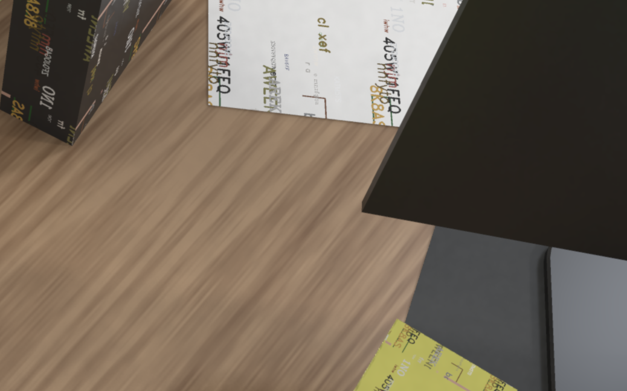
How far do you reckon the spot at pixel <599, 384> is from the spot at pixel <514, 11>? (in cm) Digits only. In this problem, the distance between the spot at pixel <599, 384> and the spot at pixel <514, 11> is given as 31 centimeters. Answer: 31
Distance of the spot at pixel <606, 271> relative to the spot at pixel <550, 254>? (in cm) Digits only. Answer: 3.7
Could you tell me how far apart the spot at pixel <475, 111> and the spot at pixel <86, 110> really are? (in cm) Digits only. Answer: 27.2
